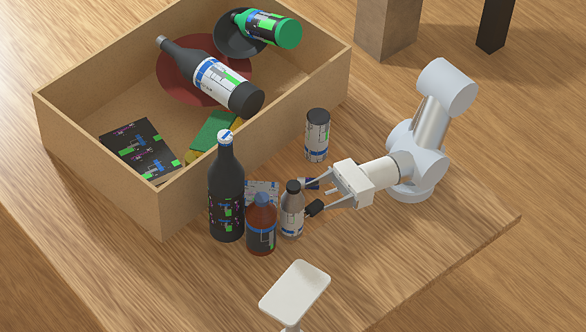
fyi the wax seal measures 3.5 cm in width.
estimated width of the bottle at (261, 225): 6 cm
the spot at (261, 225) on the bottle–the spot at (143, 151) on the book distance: 38 cm
